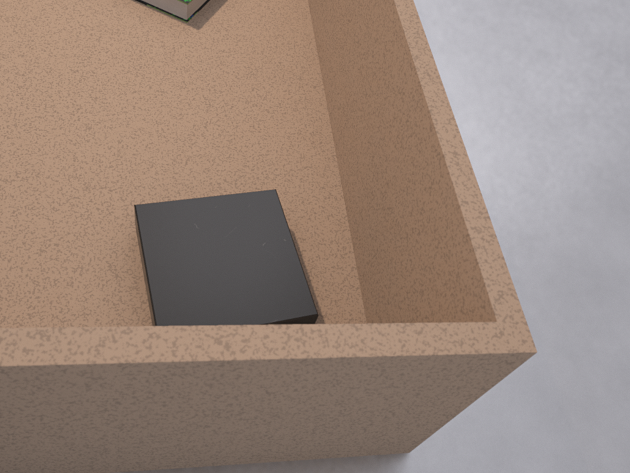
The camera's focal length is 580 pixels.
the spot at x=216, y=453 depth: 0.241 meters
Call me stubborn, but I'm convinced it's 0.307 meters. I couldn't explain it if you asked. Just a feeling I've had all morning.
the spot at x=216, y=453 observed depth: 0.241 meters
